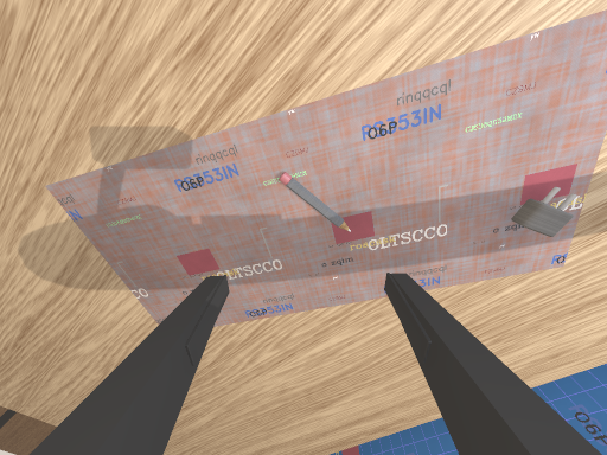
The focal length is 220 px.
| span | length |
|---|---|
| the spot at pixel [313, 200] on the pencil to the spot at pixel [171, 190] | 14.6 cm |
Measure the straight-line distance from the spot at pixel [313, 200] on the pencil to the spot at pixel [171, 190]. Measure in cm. The distance from the spot at pixel [313, 200] on the pencil to the spot at pixel [171, 190] is 14.6 cm.
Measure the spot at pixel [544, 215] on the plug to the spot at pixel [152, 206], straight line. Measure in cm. The Euclidean distance from the spot at pixel [544, 215] on the plug to the spot at pixel [152, 206] measures 38.6 cm.
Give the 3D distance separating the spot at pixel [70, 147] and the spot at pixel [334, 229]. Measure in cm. The straight-line distance between the spot at pixel [70, 147] and the spot at pixel [334, 229] is 26.9 cm.
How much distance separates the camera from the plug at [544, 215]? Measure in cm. Seen from the camera, the plug at [544, 215] lies at a depth of 20.3 cm.
